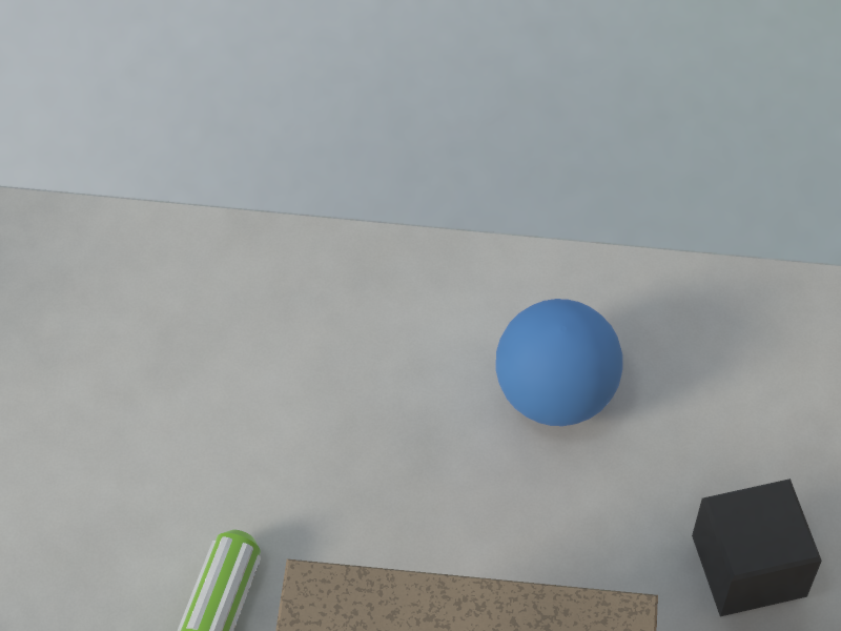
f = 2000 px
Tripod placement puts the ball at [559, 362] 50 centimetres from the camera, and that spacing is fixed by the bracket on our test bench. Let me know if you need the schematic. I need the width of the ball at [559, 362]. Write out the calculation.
Depth ≈ 50.0 cm, as given
Endpoints: (496, 362), (622, 362)
Size in the image = 622 − 496 = 126 px
Actual size = depth × size in the image / focal length = 50.0 × 126 / 2000 = 3.1 cm
